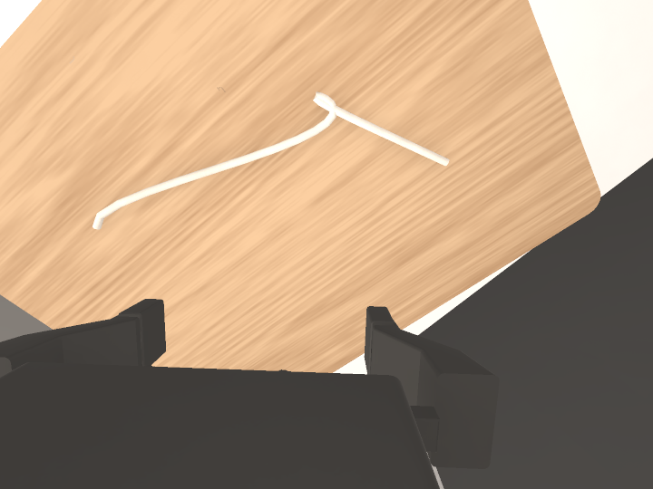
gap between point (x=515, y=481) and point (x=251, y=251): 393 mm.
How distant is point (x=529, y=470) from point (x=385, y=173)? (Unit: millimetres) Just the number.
381
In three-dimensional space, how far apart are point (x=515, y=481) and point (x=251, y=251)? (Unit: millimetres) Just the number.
393
